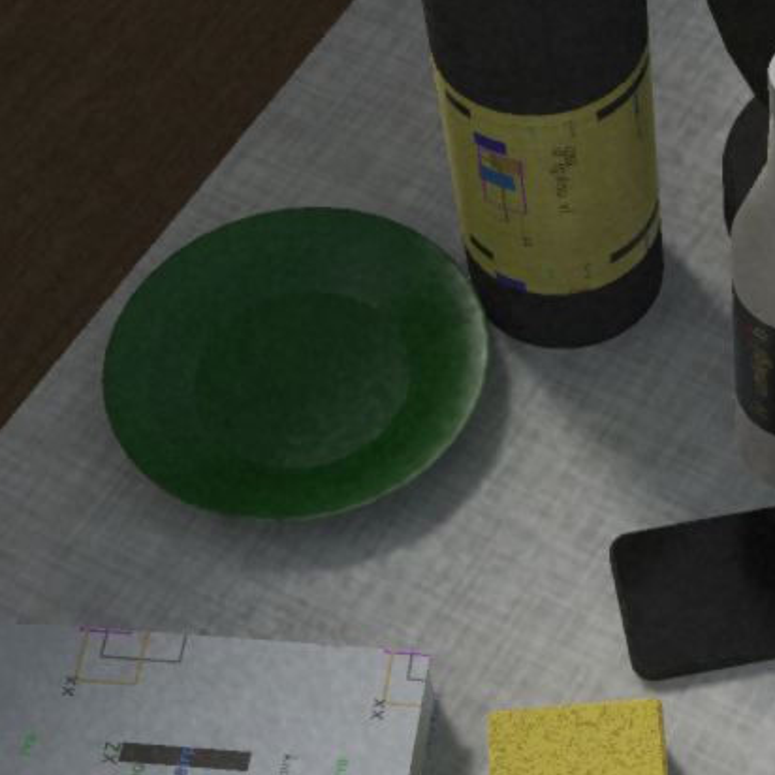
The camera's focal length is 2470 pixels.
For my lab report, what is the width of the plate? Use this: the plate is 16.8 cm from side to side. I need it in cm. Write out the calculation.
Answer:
Actual size = 16.8 cm, as given
No estimate is needed, so the answer is 16.8 cm.
